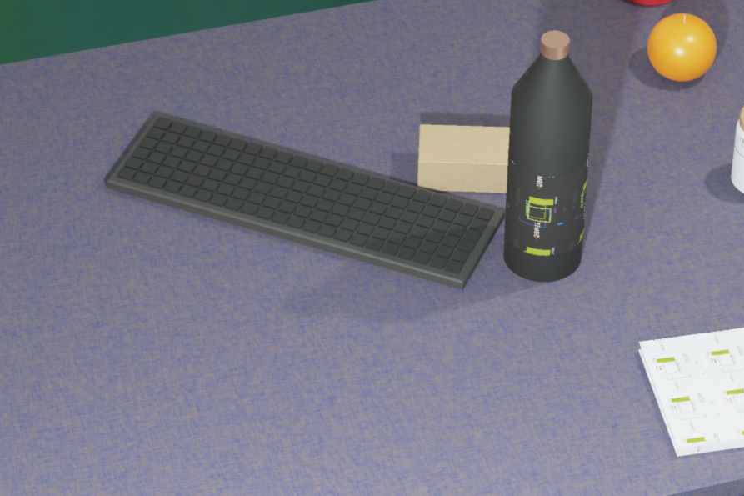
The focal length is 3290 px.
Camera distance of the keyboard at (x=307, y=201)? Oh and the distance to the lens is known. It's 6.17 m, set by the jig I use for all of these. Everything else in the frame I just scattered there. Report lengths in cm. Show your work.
Depth = 617.0 cm (your figure)
So the depth is 617.0 cm.
